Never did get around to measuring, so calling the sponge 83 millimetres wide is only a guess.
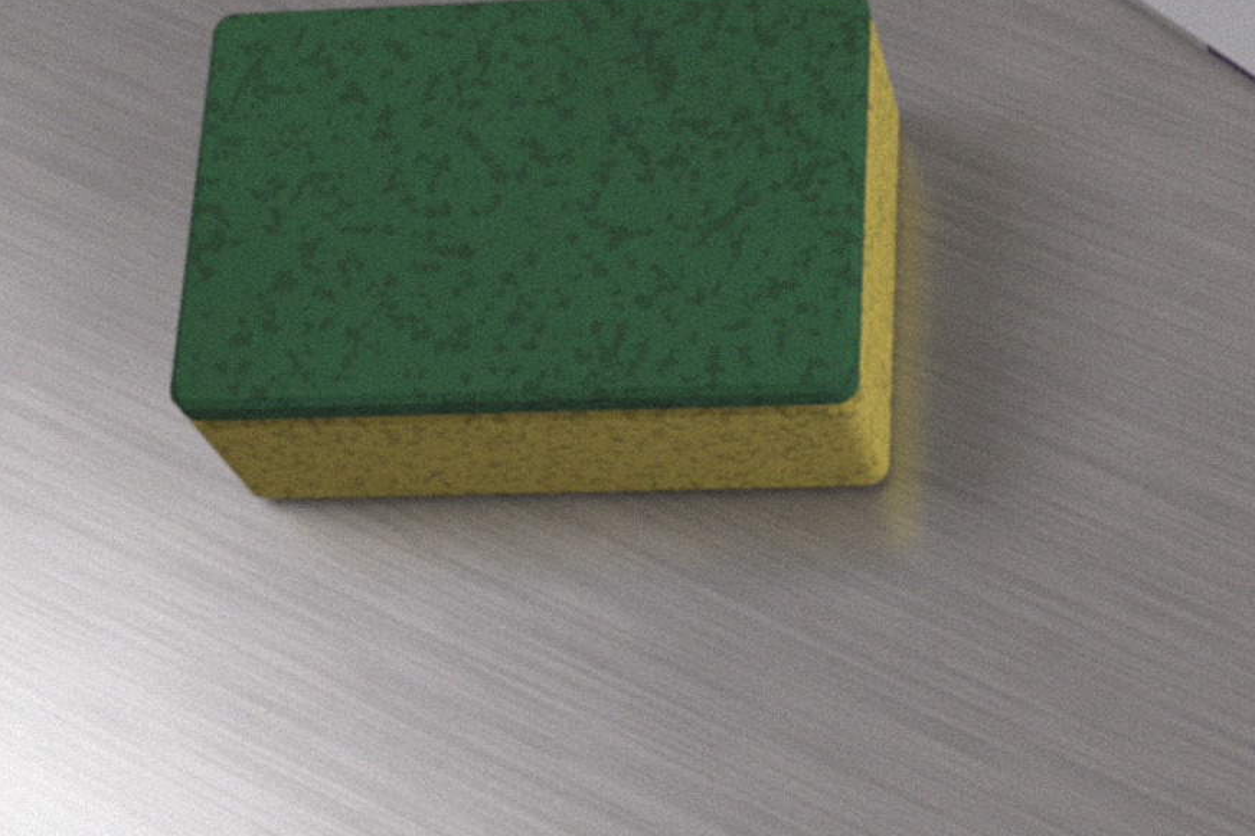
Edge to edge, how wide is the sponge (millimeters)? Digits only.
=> 66
